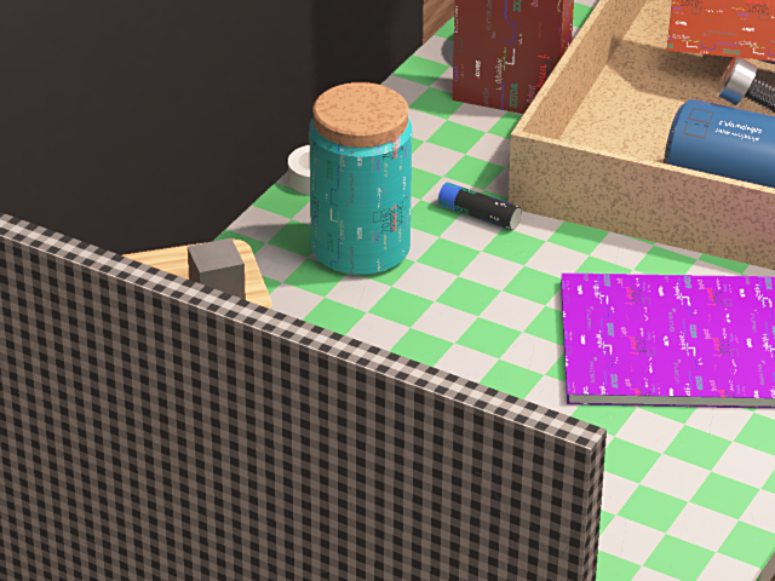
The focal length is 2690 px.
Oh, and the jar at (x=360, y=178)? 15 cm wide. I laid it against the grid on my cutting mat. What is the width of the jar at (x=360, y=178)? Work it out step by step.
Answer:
Physical size ≈ 15.0 cm (given)
There's nothing to calculate: the width is 15.0 cm.
